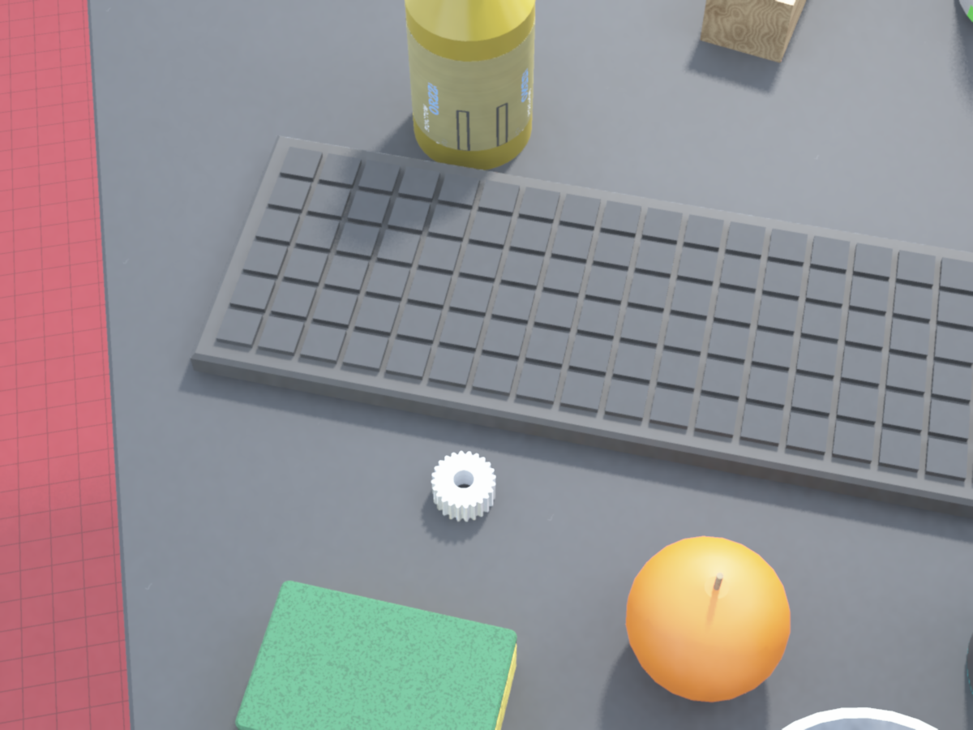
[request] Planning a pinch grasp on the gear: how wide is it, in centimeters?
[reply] 2.6 cm
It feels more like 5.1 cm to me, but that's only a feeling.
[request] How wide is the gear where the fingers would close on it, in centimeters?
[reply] 2.6 cm
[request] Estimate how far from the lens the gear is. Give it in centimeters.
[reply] 62.3 cm
